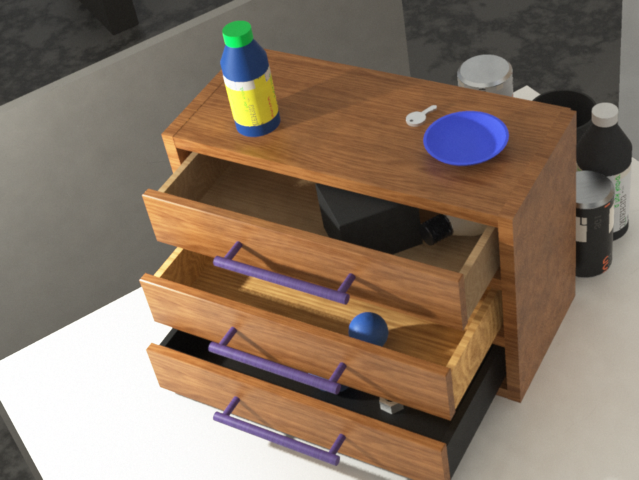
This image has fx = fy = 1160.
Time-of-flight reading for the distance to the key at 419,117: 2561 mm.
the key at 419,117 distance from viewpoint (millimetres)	2561
